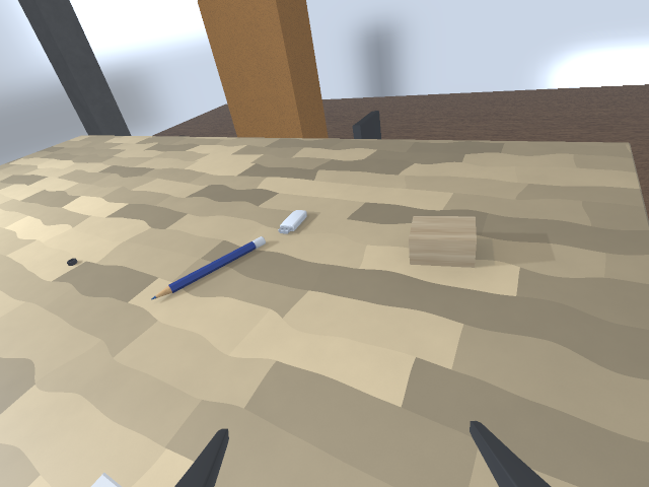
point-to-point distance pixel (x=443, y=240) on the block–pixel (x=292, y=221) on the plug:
7 inches
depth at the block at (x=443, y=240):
13 inches
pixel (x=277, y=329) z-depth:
12 inches
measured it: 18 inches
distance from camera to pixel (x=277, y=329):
18 inches
